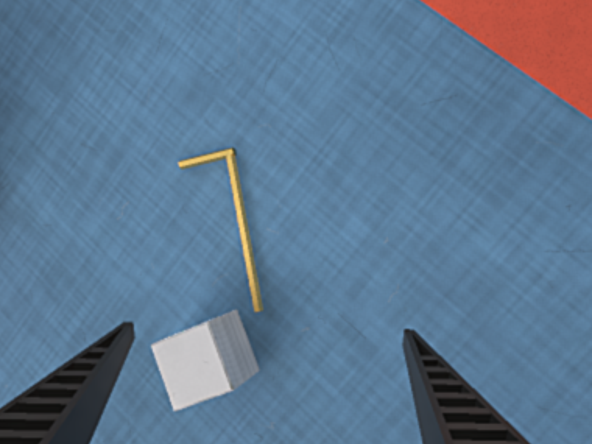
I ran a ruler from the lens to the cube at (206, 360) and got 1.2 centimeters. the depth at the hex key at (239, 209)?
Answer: 21.8 centimeters
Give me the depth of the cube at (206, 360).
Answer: That 1.2 centimeters doesn't fit this picture. I'd estimate 19.7 centimeters.
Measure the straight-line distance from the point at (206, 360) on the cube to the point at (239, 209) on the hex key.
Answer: 6.1 centimeters
